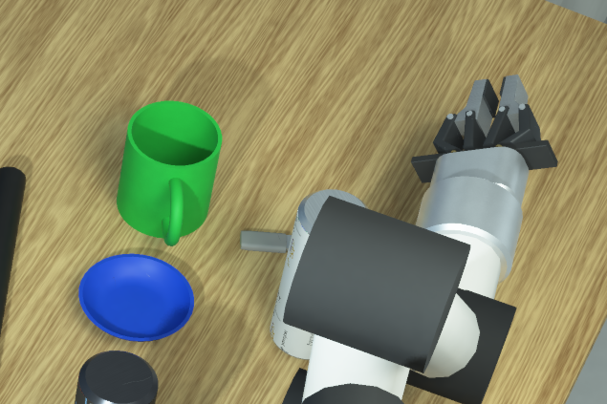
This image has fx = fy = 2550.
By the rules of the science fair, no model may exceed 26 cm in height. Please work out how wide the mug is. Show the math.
Distance from the camera ≈ 191.7 cm
Edges: (122, 163), (213, 181)
Size in pixels = sqrt((213 - 122)^2 + (181 - 163)^2) = 93 px
Real size = distance from the camera * size in pixels / focal length = 191.7 * 93 / 2550 = 7.0 cm
